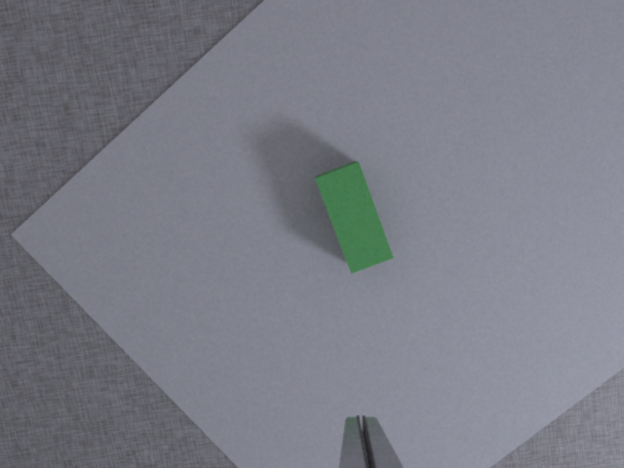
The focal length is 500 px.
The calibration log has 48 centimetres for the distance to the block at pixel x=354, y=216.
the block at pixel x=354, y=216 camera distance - 48 centimetres
